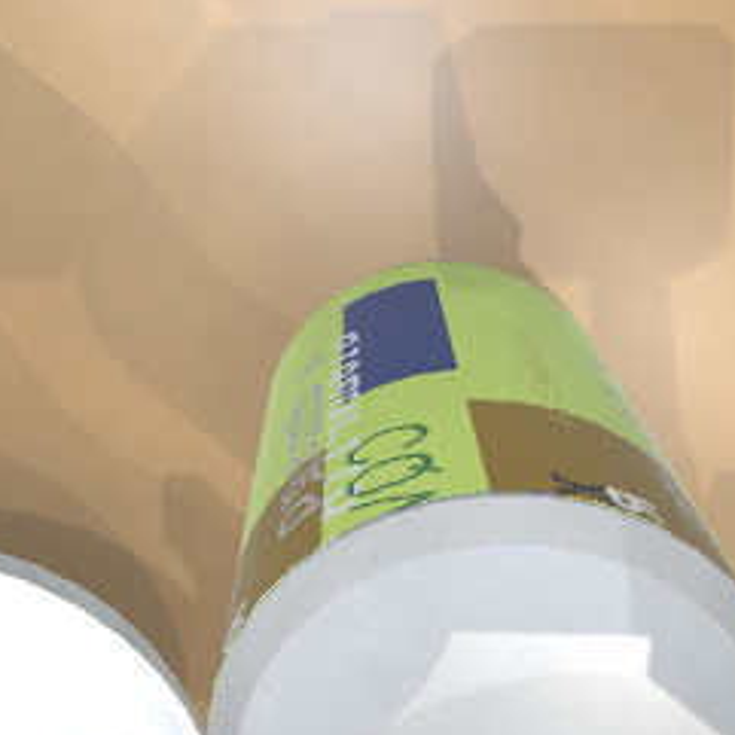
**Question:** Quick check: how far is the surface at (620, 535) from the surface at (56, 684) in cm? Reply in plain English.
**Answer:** That's roughly 17.7 centimetres.

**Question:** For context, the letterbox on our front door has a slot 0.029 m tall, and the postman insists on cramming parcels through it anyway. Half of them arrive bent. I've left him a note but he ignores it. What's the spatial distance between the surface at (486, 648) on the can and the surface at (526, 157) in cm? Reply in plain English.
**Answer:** About 11.8 centimetres, straight-line.

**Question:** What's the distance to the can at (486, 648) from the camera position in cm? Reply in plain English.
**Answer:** Depth: 12.8 centimetres.

